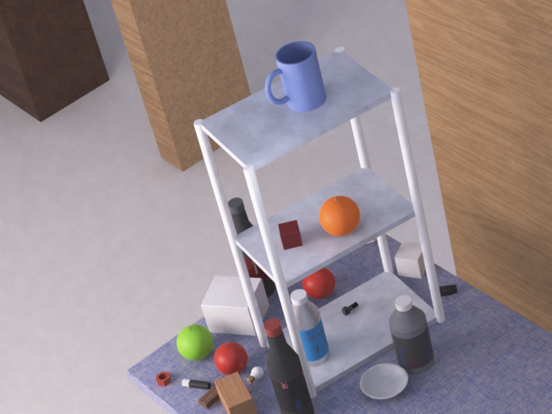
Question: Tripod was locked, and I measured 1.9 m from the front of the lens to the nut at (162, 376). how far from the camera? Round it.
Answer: 1.9 m

